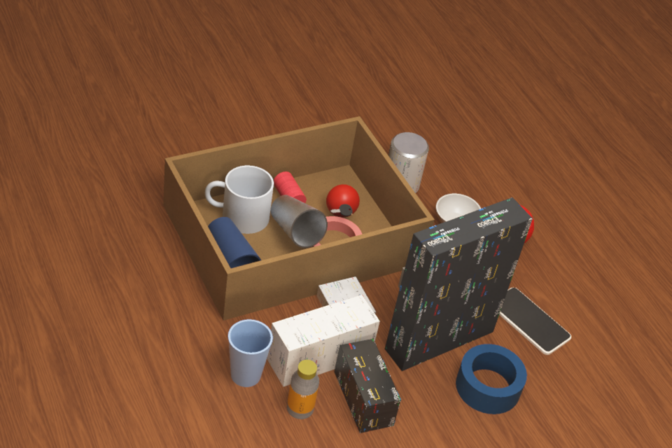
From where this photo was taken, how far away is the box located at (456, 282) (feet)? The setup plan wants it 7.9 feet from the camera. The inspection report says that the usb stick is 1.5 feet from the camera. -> 6.2
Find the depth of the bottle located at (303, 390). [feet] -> 6
